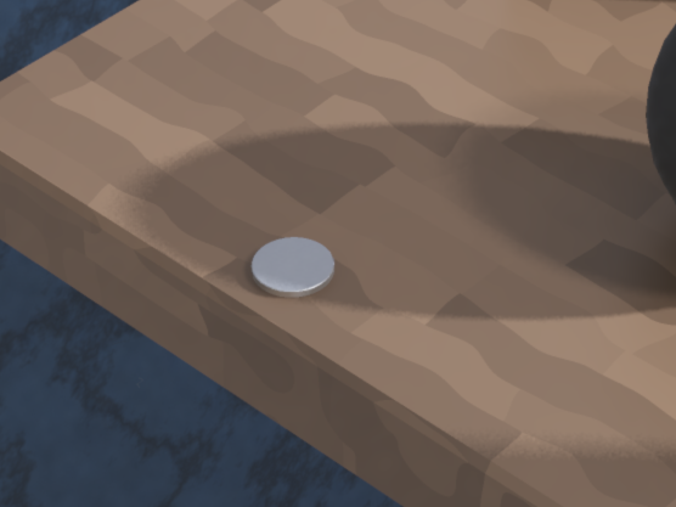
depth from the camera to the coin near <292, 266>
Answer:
50.4 cm
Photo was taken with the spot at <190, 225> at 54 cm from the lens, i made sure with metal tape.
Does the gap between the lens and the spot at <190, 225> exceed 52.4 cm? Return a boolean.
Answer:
true
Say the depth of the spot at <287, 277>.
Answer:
52.2 cm
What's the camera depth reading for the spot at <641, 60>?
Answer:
58.7 cm
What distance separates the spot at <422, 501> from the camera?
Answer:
50.3 cm
